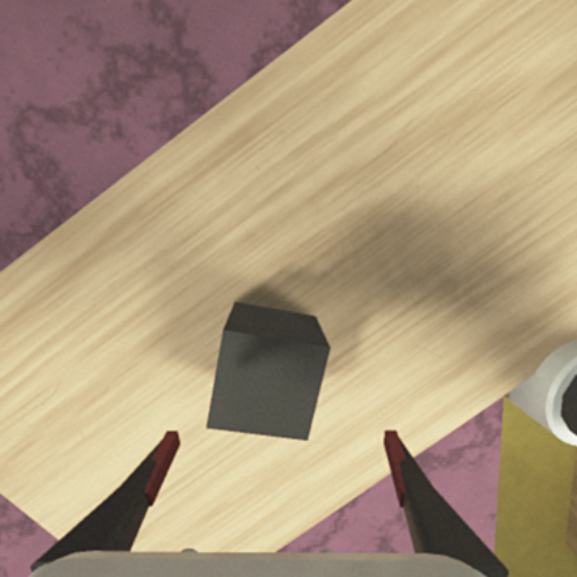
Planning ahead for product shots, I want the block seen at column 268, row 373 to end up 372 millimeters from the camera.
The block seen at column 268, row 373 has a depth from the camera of 186 millimeters.
